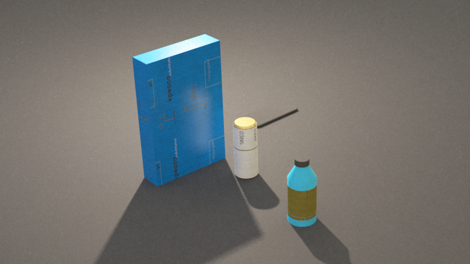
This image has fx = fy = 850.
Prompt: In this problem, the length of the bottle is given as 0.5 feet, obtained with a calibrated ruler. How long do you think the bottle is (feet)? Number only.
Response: 0.5

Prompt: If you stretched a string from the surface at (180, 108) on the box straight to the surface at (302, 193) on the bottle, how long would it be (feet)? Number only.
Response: 1.1

